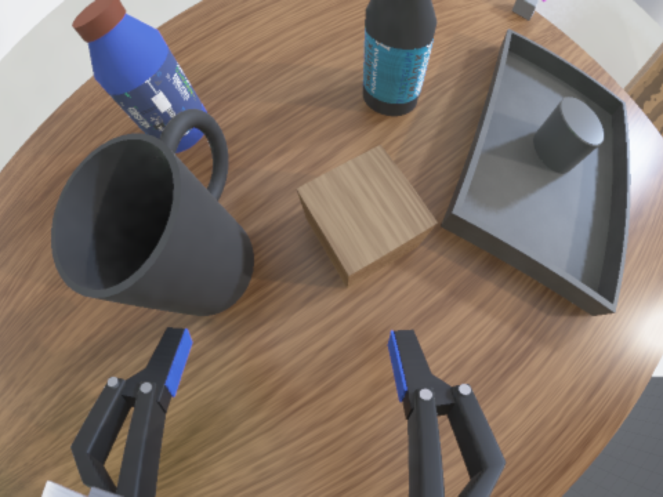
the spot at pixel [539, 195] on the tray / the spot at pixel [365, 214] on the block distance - 14.5 cm.
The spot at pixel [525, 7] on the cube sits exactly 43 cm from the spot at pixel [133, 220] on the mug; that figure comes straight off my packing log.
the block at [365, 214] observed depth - 15.4 cm.
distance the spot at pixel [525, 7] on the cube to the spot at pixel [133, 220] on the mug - 43 cm.
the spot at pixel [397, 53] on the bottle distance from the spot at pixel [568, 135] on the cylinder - 12.8 cm.
